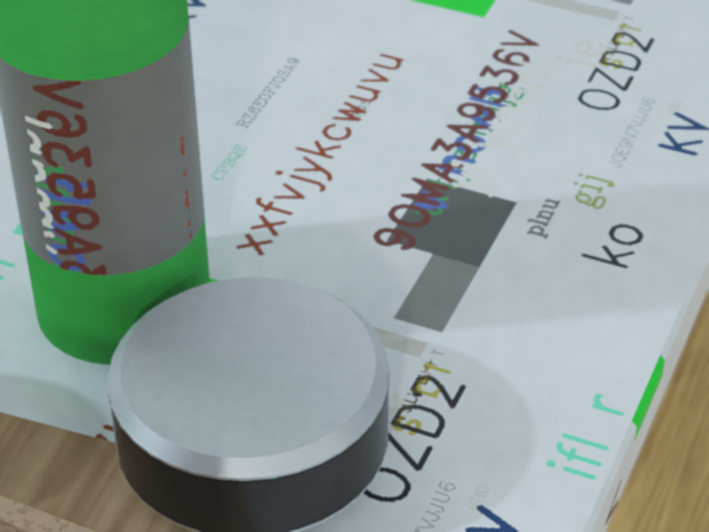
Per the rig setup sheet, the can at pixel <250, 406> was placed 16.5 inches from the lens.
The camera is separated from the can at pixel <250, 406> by 16.5 inches.
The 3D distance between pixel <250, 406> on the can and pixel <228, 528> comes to 1.2 inches.
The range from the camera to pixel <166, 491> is 16.5 inches.
